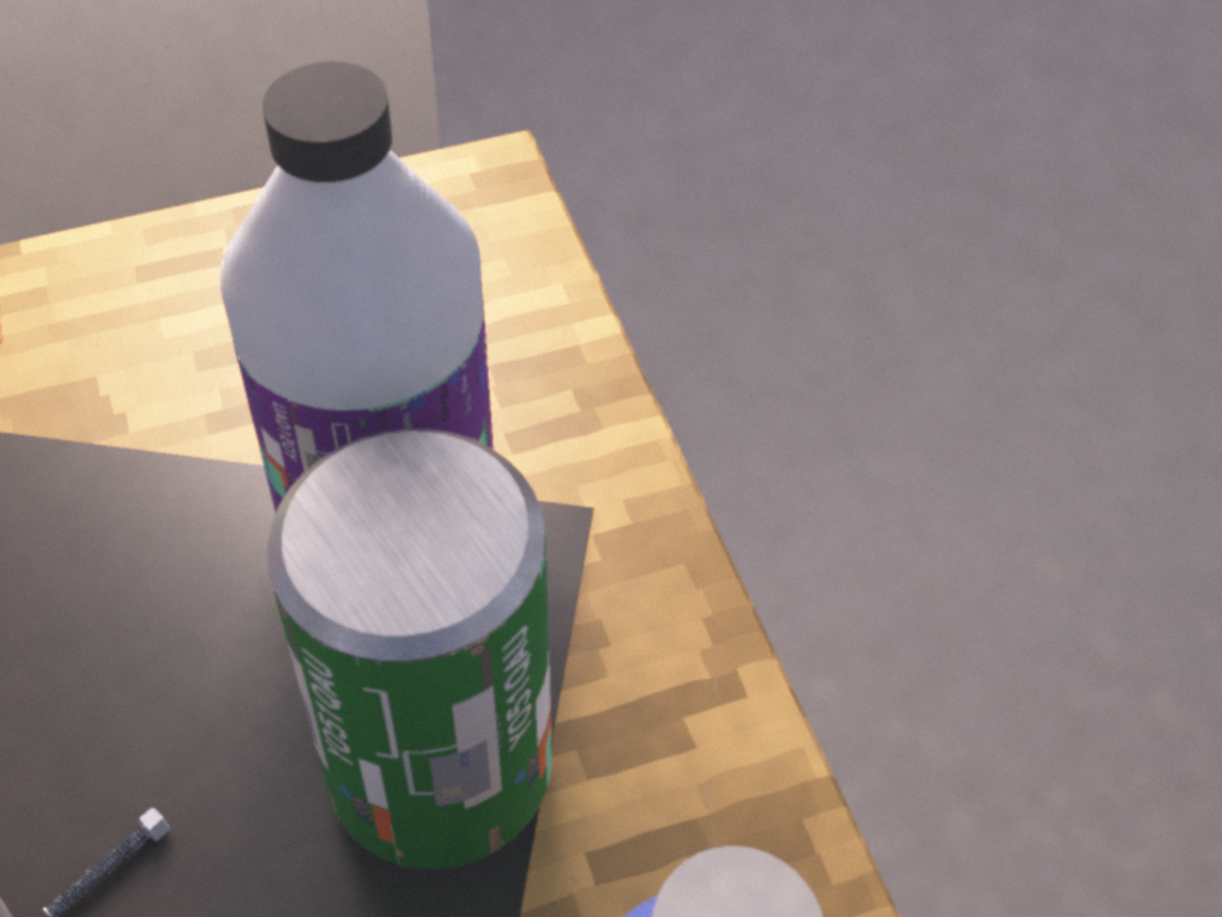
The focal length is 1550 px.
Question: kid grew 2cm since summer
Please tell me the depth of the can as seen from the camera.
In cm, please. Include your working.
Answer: Physical size ≈ 6.2 cm
Edges: (299, 681), (547, 615)
Size in the image = √((547 - 299)² + (681 - 615)²) = 257 px
Distance from the camera = focal length × physical size / size in the image = 1550 × 6.2 / 257 = 37.4 cm
